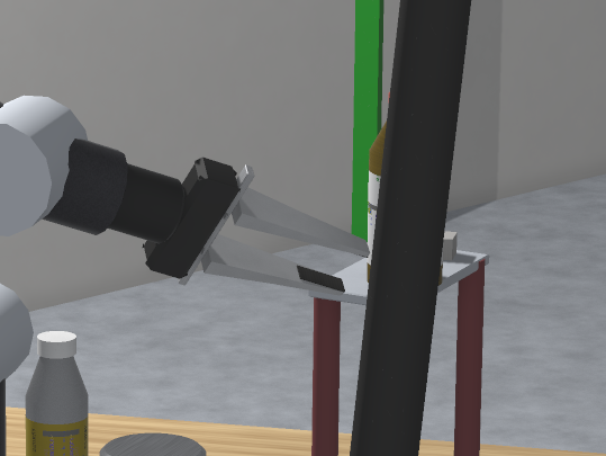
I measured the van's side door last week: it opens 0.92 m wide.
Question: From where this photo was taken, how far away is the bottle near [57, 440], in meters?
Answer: 2.66

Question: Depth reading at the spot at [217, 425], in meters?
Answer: 2.96

